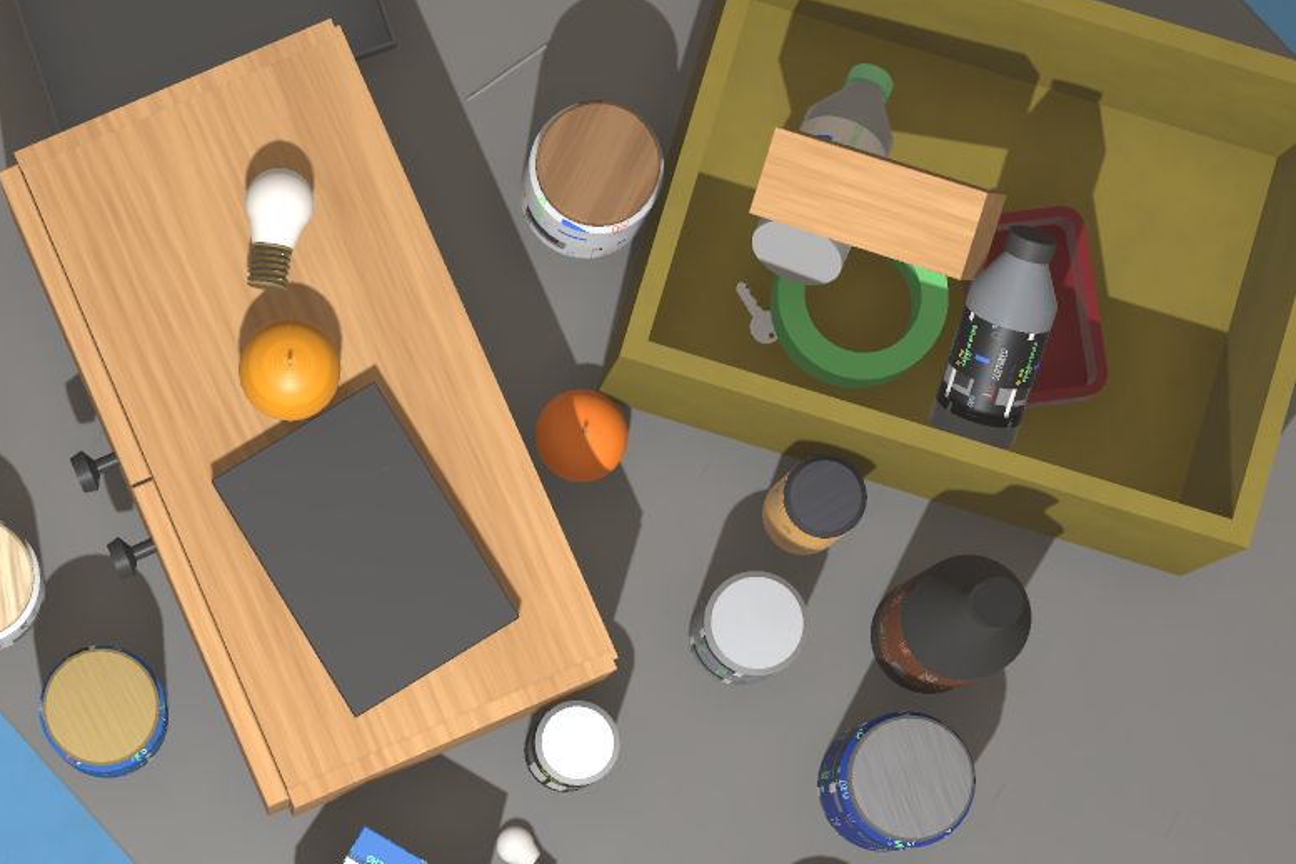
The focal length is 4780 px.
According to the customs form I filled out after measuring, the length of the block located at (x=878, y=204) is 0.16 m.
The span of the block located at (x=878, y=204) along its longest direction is 0.16 m.
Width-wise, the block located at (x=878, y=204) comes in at 0.06 m.
